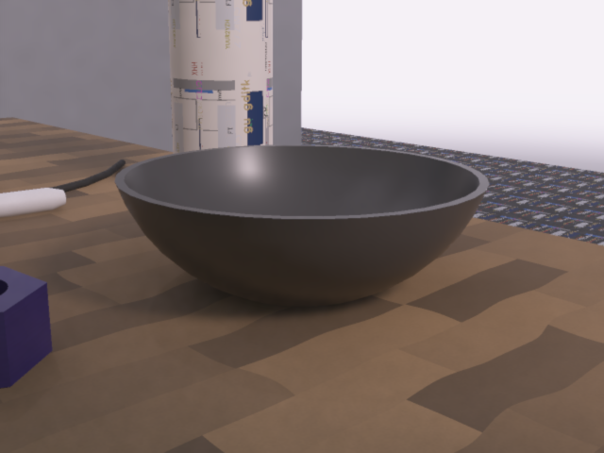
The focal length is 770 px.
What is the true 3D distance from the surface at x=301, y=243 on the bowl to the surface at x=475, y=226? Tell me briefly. Close to 159 mm.
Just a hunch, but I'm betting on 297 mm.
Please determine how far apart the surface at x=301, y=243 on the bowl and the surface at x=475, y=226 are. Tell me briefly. Roughly 159 mm.
